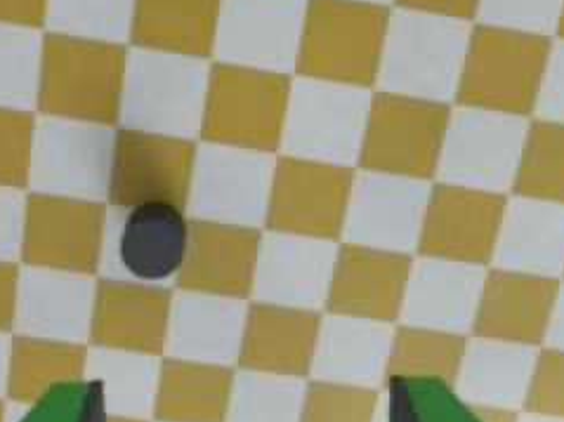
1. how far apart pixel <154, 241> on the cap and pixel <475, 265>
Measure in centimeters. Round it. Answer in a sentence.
Between pixel <154, 241> on the cap and pixel <475, 265>, the distance is 9 cm.
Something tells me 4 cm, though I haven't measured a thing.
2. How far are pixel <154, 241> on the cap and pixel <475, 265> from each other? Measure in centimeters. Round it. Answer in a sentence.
In the real scene, pixel <154, 241> on the cap and pixel <475, 265> are separated by 9 cm, point to point.
